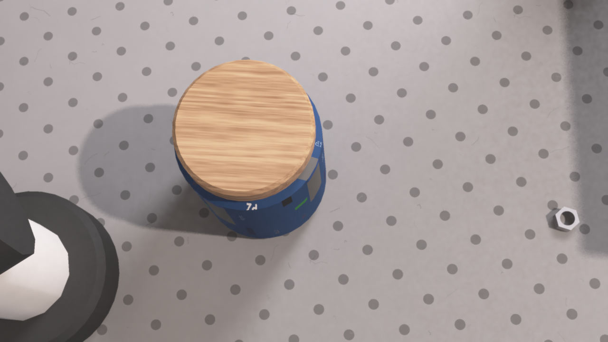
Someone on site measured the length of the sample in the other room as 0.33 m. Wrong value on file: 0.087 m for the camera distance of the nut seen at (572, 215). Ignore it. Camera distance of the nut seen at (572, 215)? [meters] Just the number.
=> 0.461
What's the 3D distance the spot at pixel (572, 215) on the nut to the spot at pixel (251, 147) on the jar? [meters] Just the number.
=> 0.212
